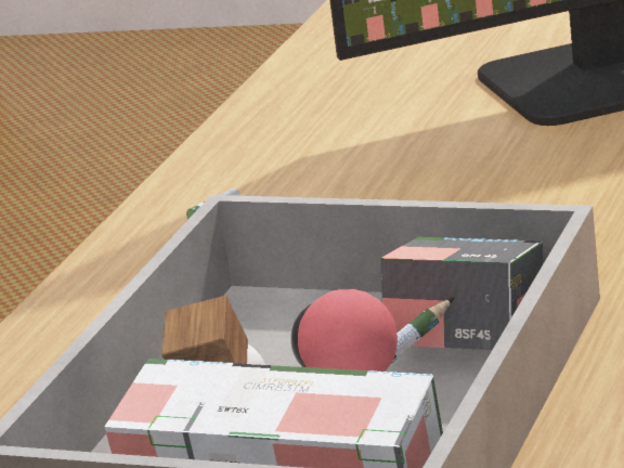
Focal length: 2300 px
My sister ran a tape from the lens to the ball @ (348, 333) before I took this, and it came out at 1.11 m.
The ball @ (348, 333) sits 1.11 m from the camera.
